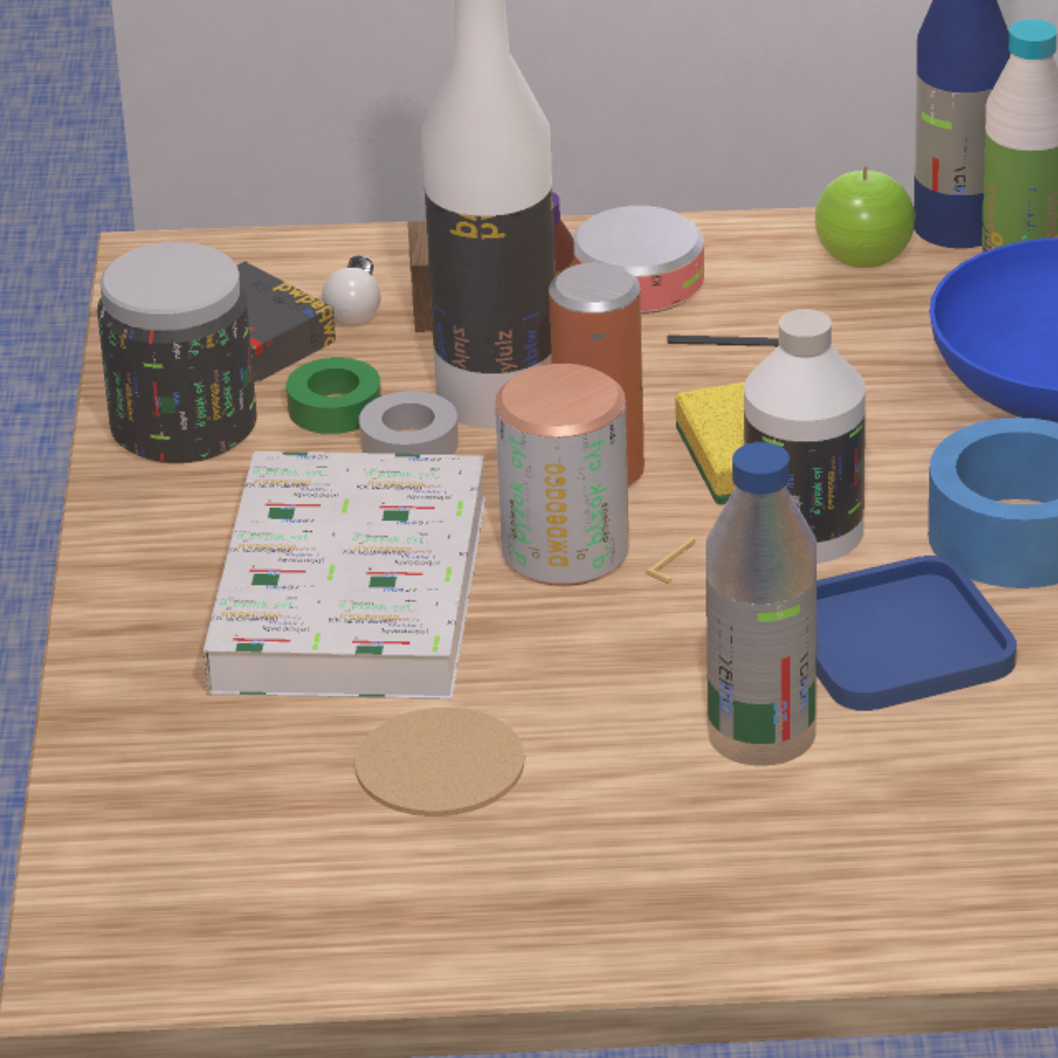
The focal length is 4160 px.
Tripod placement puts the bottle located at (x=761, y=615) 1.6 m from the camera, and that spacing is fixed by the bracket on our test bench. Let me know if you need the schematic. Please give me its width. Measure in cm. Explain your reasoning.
Distance = 160.0 cm (given)
Opposite edges: (706, 603), (815, 603)
Apparent size = 815 - 706 = 109 px
Physical size = distance * apparent size / focal length = 160.0 * 109 / 4160 = 4.2 cm
